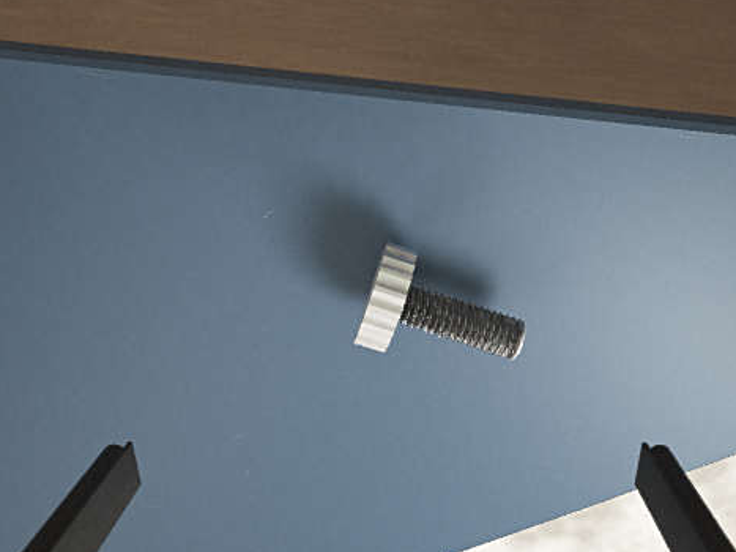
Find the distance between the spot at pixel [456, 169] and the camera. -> 14.6 cm
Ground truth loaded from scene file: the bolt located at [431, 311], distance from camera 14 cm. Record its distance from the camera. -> 14 cm
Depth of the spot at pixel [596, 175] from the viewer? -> 13.7 cm
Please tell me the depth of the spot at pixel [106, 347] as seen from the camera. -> 17.8 cm
